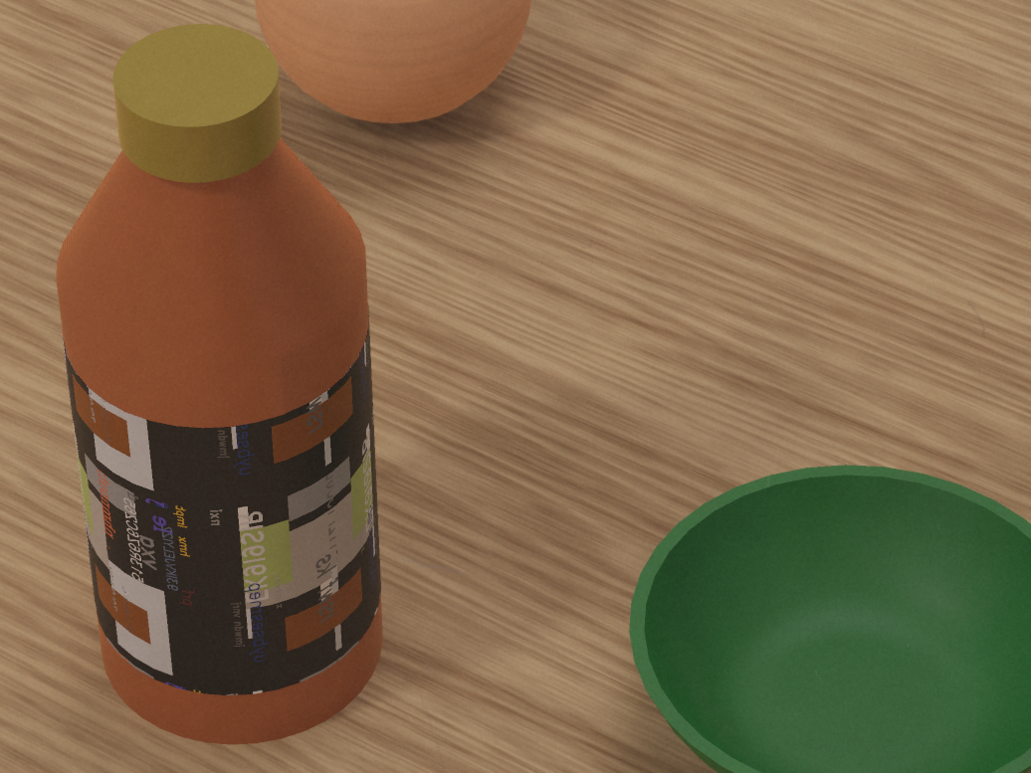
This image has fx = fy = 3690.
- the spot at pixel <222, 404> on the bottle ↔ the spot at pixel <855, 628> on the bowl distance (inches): 6.2
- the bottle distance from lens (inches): 27
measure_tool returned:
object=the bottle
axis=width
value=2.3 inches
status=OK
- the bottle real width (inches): 2.3
